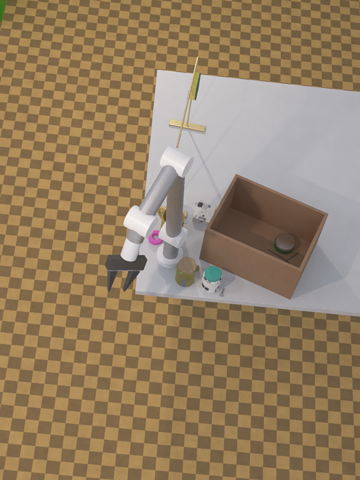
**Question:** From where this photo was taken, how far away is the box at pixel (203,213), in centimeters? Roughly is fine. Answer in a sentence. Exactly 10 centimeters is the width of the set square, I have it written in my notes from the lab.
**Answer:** Along the camera's viewing axis, the box at pixel (203,213) is 411 centimeters out.

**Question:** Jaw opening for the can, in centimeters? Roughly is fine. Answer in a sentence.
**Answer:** The width of the can is 8 centimeters.

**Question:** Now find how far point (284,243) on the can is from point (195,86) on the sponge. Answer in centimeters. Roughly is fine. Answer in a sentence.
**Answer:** From point (195,86) on the sponge to point (284,243) on the can it is 73 centimeters.

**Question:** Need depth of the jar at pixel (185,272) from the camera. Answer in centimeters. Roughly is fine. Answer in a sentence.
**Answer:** The jar at pixel (185,272) is at a depth of 385 centimeters.

